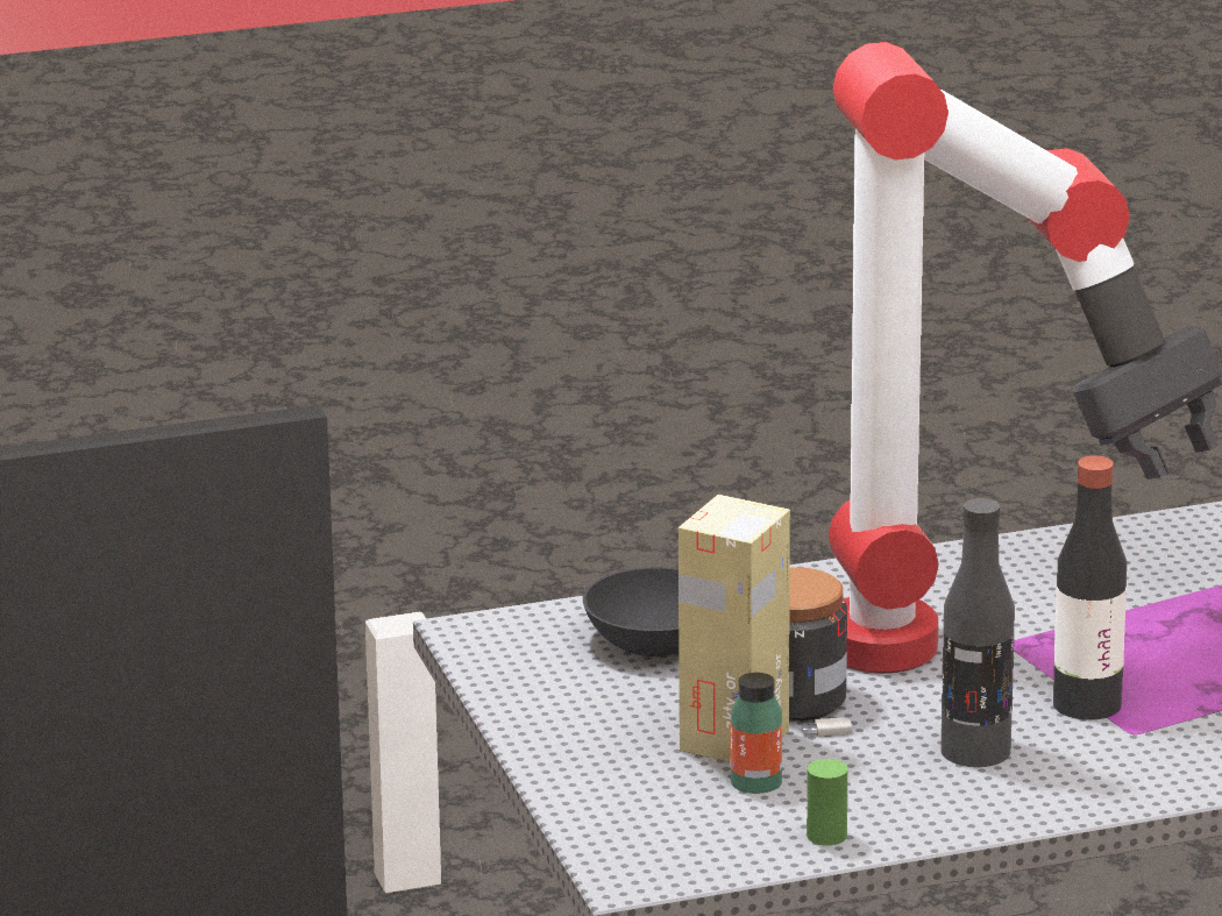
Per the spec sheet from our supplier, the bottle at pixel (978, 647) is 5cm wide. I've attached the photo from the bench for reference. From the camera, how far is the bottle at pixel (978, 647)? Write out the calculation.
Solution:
Physical span = 5.0 cm (as stated)
Edge pixels: (943, 631), (1014, 633)
Span in the image = √((1014 - 943)² + (633 - 631)²) = 71 px
Focal length ≈ 4620 px
Distance = focal length × physical span / span in the image = 4620 × 5.0 / 71 = 325.4 cm
